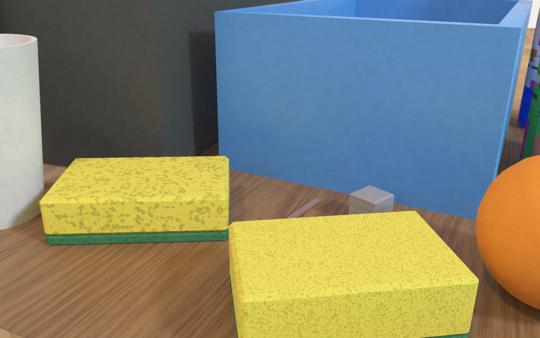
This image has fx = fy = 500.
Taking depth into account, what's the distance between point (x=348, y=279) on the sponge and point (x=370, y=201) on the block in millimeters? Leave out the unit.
111
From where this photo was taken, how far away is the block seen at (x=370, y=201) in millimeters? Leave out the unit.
304
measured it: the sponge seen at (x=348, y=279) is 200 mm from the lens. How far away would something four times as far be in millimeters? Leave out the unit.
800
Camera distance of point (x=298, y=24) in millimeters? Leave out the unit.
334
